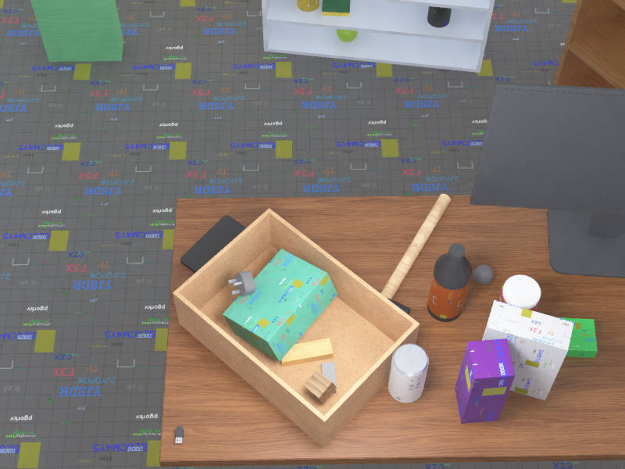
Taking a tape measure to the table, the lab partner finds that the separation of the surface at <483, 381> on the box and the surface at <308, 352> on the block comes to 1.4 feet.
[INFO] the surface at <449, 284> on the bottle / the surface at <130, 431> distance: 4.7 feet.
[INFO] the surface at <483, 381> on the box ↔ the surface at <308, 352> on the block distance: 1.4 feet.
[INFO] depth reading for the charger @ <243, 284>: 7.5 feet.
